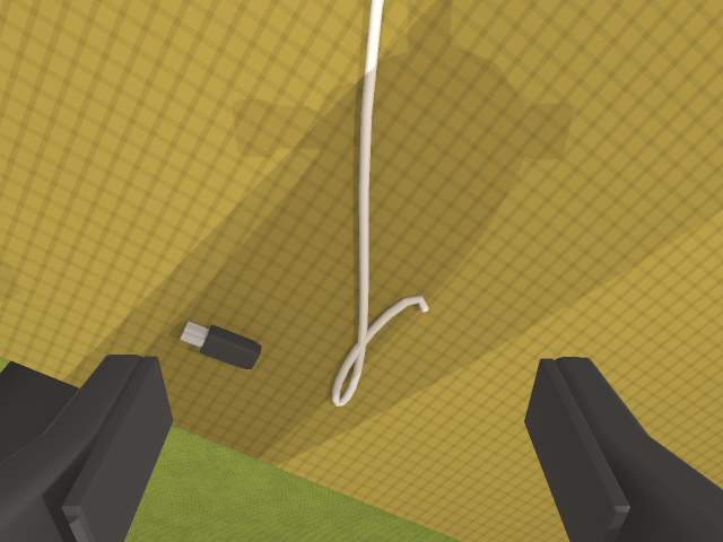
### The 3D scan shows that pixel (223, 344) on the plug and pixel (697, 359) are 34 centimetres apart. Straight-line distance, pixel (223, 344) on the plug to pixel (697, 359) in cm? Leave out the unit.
34

